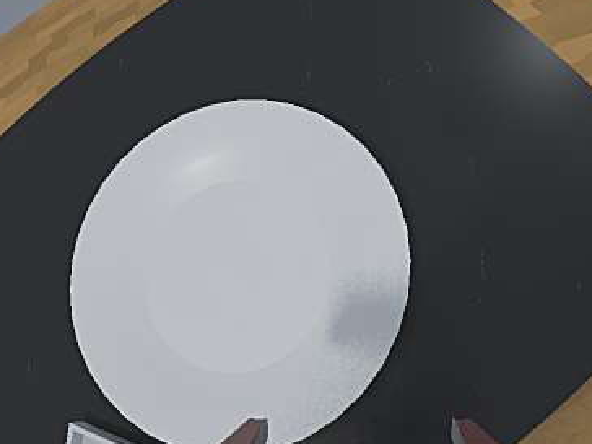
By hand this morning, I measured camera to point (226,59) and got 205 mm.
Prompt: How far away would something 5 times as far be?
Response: 1025 mm

